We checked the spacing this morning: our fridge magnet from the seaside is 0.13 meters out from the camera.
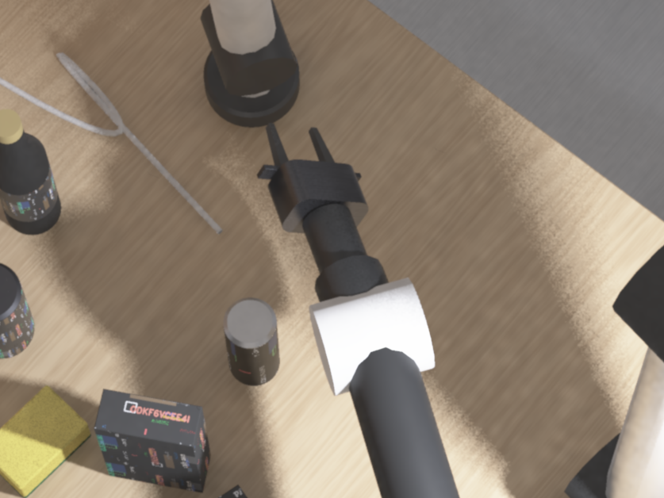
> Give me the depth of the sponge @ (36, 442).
2.55 meters.
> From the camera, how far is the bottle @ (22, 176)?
2.53 meters.
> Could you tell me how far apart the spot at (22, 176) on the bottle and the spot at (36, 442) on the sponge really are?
0.27 meters.
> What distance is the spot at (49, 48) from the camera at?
2.75 meters.
